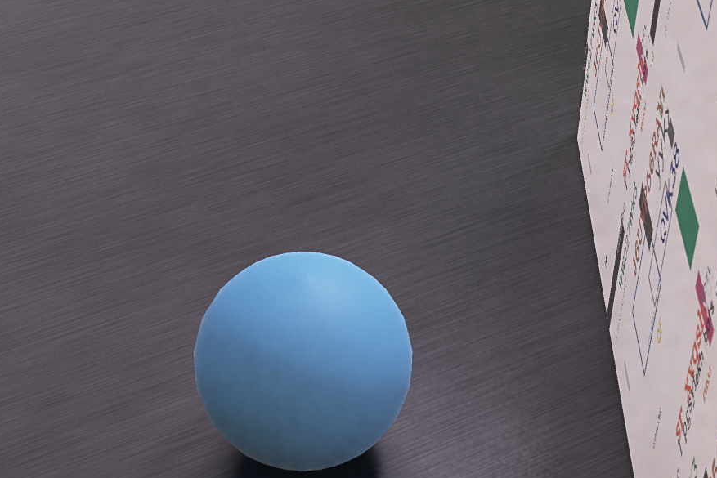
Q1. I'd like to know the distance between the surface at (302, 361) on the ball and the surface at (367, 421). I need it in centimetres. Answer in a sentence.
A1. Measured point to point, the surface at (302, 361) on the ball and the surface at (367, 421) are 2.8 centimeters apart.

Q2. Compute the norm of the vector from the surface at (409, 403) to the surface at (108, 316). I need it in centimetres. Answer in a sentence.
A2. Between the surface at (409, 403) and the surface at (108, 316), the distance is 11.3 centimeters.

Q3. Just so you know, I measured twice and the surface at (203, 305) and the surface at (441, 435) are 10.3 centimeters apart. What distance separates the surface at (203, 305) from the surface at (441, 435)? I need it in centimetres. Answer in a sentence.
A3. The surface at (203, 305) and the surface at (441, 435) are 10.3 centimeters apart.

